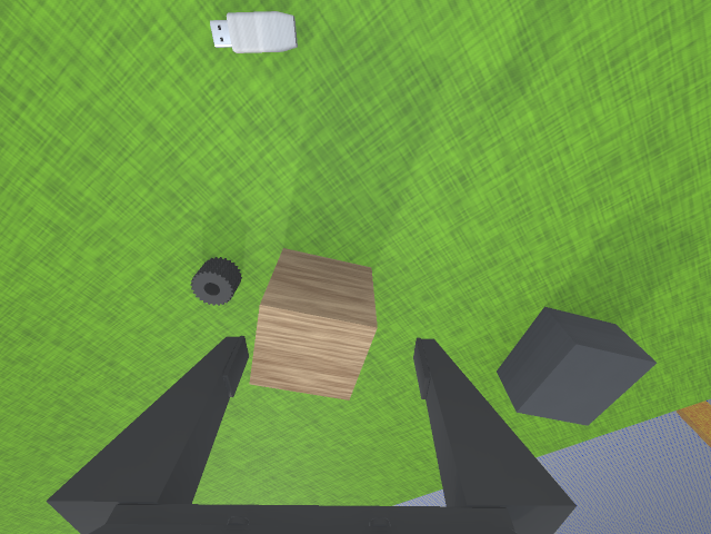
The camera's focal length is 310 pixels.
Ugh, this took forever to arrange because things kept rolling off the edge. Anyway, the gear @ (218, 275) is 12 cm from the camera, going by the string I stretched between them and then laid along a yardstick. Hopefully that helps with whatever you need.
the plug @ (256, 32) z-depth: 9 cm
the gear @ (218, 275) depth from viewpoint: 12 cm
